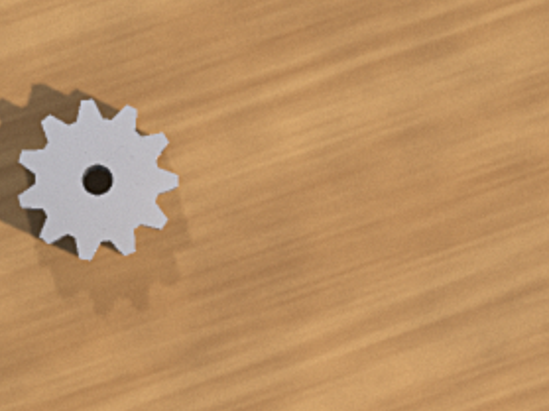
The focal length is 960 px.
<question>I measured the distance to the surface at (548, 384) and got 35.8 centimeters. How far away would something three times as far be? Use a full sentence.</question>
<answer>Going by the figure you gave, it's 107.4 centimeters.</answer>
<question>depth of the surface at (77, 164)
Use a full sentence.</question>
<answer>Along the camera's viewing axis, the surface at (77, 164) is 31.1 centimeters out.</answer>
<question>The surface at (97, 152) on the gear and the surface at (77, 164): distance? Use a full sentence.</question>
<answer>The surface at (97, 152) on the gear and the surface at (77, 164) are 0.8 centimeters apart.</answer>
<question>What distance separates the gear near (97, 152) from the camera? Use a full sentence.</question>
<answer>The gear near (97, 152) sits 31.3 centimeters from the camera.</answer>
